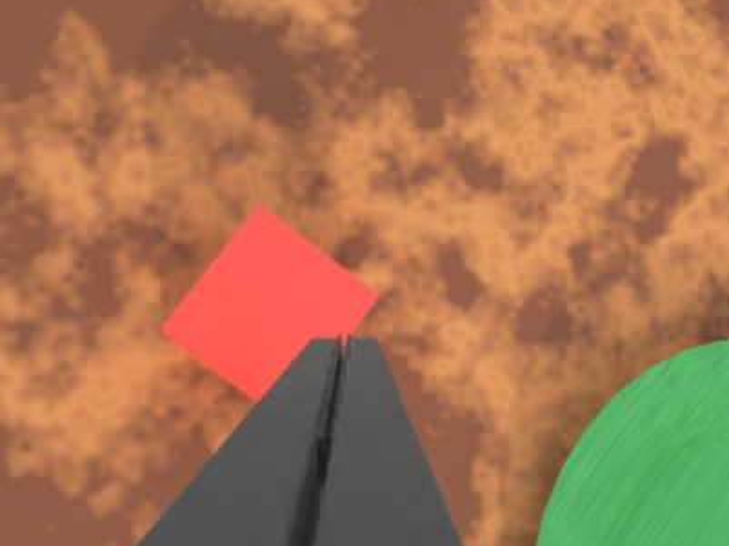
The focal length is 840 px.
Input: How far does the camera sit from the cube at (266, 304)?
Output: Looks like 219 millimetres.
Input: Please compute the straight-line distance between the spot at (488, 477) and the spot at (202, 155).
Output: The distance is about 134 millimetres.
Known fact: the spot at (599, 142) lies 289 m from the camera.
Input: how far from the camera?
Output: That 289 m doesn't fit this picture. I'd estimate 289 millimetres.
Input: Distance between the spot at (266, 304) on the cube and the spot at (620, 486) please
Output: I get 130 millimetres.
